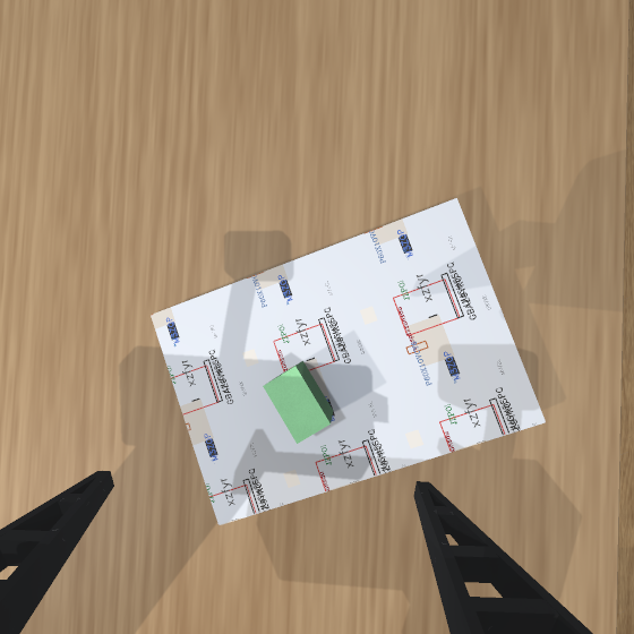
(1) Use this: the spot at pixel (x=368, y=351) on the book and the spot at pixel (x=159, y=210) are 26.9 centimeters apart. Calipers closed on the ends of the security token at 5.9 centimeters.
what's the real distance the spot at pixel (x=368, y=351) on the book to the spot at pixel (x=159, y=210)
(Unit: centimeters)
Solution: 26.9 centimeters
